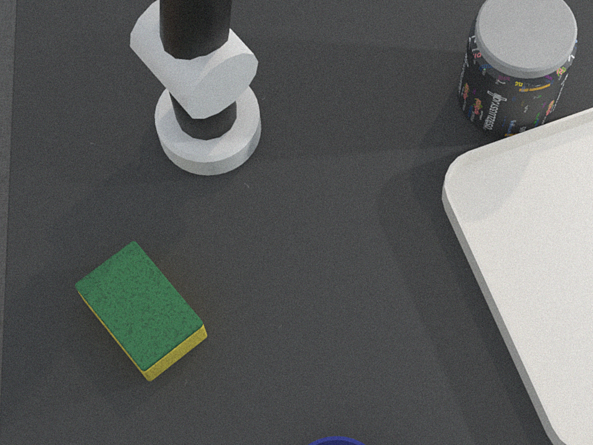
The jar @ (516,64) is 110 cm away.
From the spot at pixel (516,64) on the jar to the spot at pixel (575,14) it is 23.2 cm.
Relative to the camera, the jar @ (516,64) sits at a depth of 110 cm.
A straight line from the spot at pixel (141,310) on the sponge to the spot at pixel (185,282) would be 7.5 cm long.
